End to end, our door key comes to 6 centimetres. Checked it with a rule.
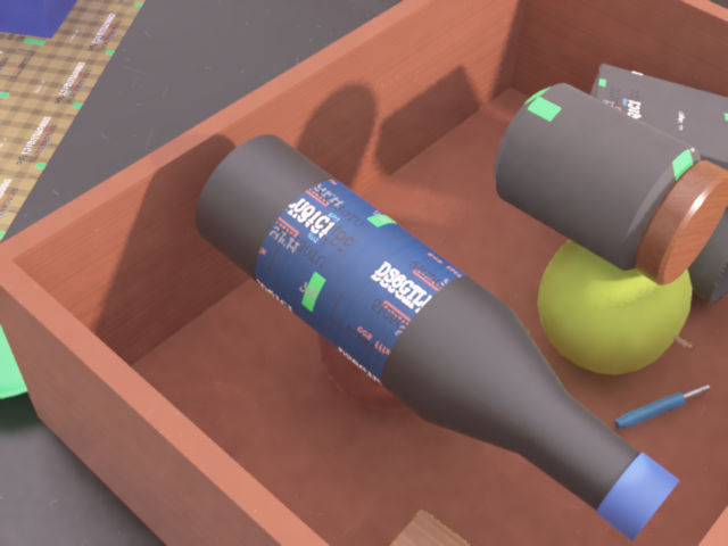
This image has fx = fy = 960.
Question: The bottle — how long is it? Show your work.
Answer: Distance from the camera ≈ 39.2 cm
Endpoints: (215, 169), (656, 510)
Apparent size = √((656 − 215)² + (510 − 169)²) = 557 px
Actual size = distance from the camera × apparent size / focal length = 39.2 × 557 / 960 = 22.7 cm
